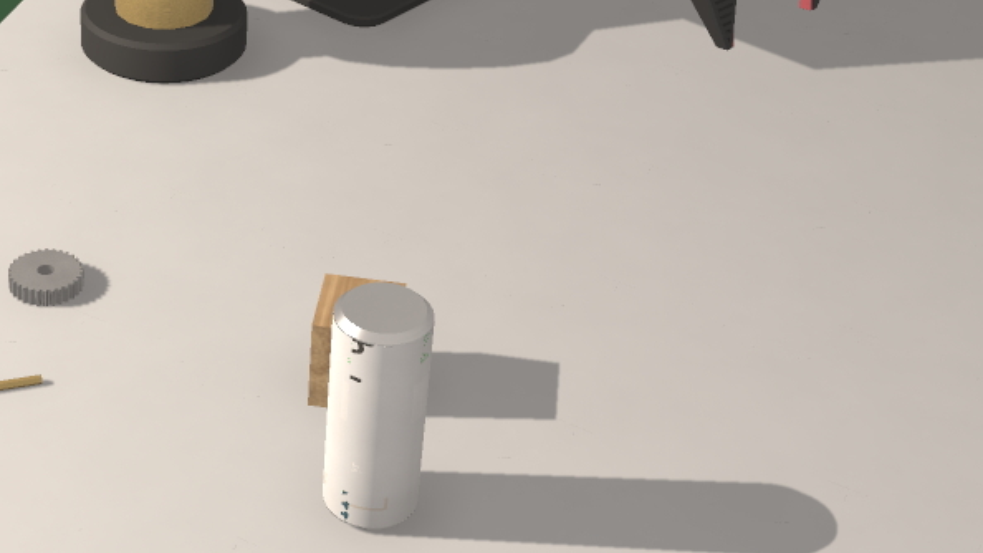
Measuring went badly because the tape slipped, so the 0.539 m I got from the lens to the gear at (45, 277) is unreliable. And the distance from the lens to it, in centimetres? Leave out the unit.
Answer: 115.8
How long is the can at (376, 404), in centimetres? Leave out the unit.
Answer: 13.9
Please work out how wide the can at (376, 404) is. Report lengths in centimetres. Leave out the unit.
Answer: 5.1
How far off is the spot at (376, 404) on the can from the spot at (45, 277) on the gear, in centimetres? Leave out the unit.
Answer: 30.4
